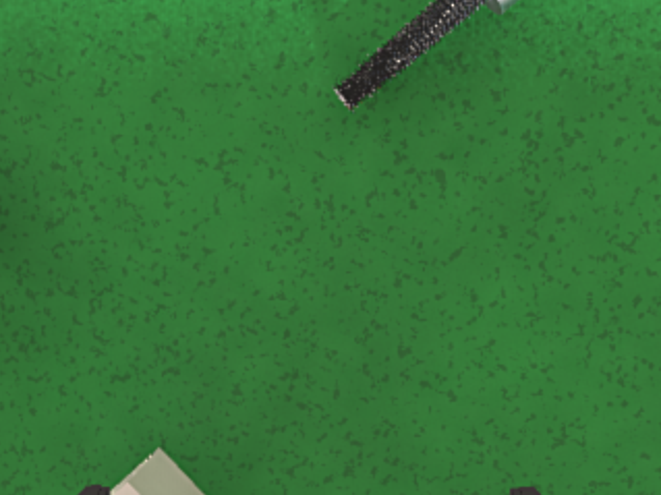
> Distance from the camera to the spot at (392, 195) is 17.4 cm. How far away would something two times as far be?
34.8 cm
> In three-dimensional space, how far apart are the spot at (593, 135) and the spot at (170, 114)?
9 cm
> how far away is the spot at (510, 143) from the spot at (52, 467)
13 cm
